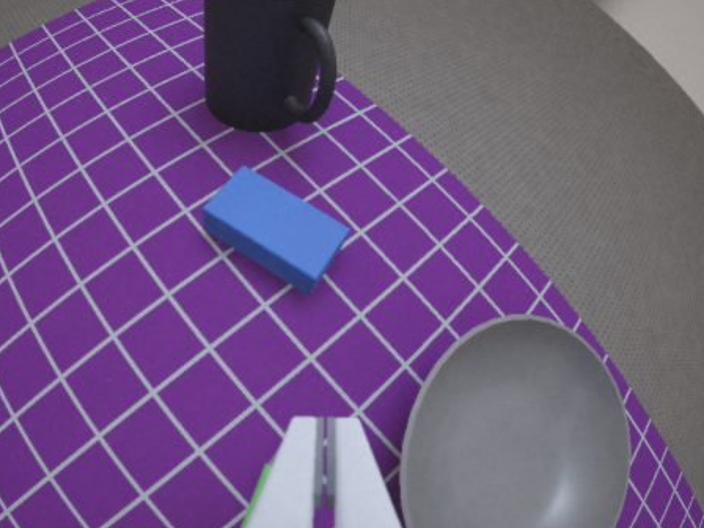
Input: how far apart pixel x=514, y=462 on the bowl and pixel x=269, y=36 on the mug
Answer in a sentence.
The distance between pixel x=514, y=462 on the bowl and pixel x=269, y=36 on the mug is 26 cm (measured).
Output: It's 26 cm, as stated.
